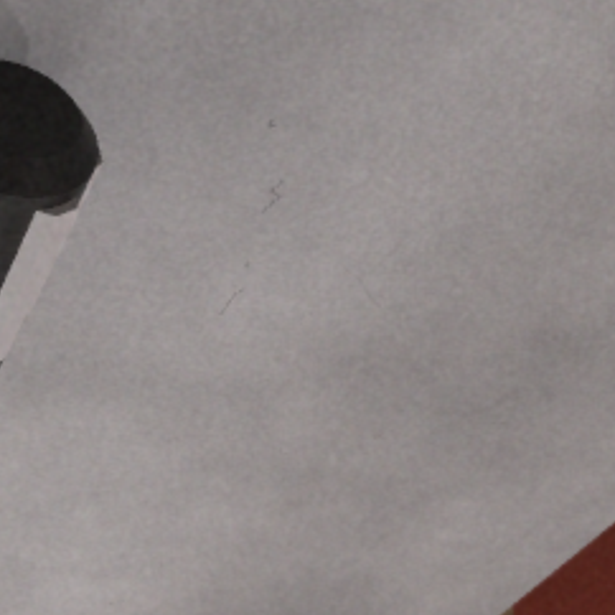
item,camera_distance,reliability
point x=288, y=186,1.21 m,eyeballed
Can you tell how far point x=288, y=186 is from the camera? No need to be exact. Approx. 0.16 m.
